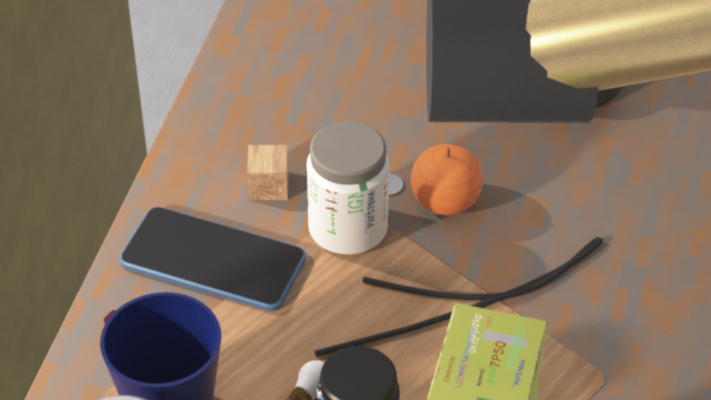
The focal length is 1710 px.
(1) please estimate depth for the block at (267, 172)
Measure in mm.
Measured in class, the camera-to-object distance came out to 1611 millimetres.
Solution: 1611 millimetres.
